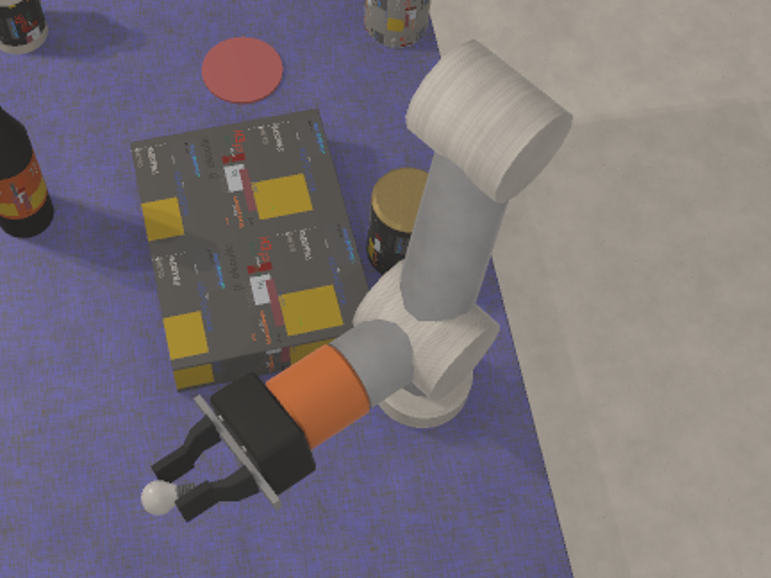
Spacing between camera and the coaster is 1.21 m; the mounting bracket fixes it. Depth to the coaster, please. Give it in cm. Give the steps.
Depth = 121.0 cm (as stated)
So the depth is 121.0 cm.
